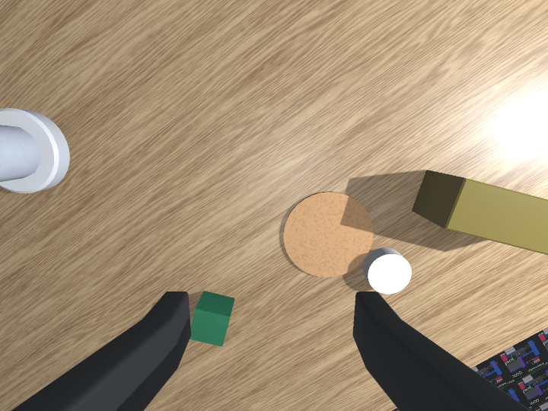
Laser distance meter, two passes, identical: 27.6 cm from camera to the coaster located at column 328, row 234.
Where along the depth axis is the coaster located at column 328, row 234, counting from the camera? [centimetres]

27.6

